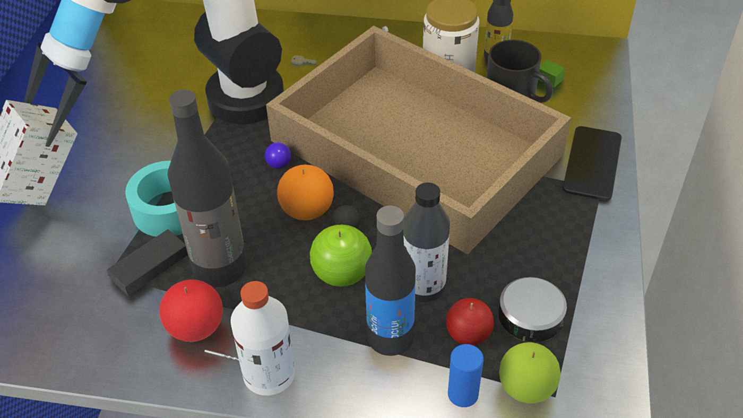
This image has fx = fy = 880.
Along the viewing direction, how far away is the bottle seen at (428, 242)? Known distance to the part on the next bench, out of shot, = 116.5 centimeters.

108.5 centimeters or so.

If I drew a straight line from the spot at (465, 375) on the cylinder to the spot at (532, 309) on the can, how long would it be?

They're about 15.8 centimeters apart.

